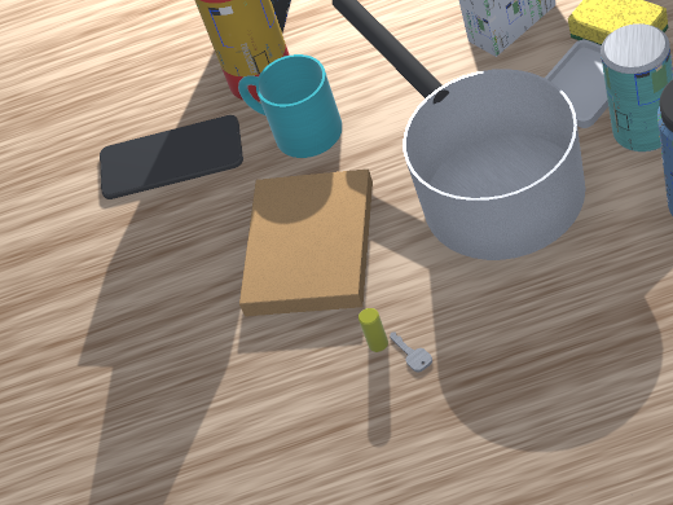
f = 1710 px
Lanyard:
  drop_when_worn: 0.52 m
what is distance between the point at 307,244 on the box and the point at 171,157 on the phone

Approx. 0.23 m.

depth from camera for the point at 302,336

Approx. 1.68 m.

